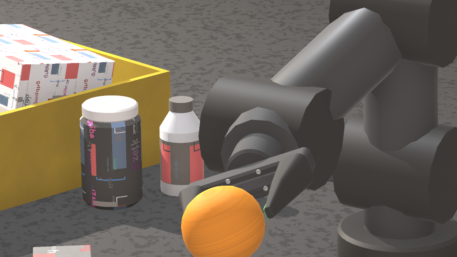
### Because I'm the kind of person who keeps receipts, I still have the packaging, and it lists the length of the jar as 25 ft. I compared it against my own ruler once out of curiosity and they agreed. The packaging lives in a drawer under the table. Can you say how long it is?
About 0.5 ft, going by the photo. Is 25 ft a typo?

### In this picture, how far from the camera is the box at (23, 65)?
approximately 8.4 ft

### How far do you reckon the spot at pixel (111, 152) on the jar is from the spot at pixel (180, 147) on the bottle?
approximately 0.3 ft

